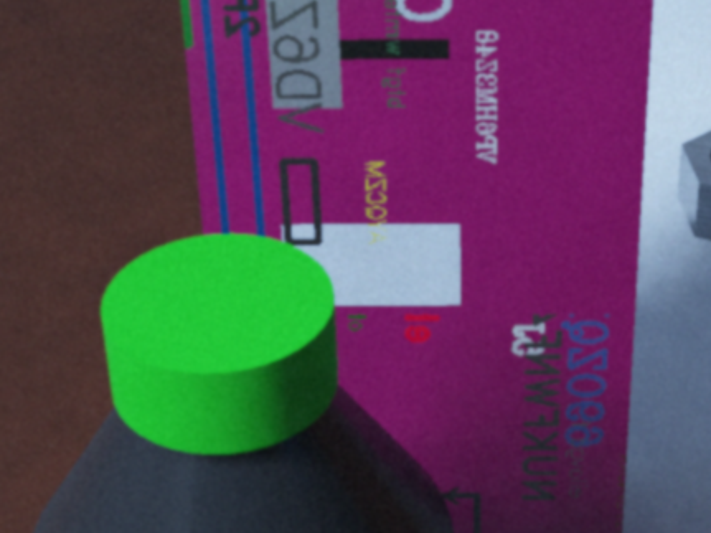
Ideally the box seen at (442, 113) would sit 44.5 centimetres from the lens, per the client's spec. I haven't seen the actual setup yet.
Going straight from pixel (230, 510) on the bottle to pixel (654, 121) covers 32.3 centimetres.
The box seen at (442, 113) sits 29.2 centimetres from the camera.
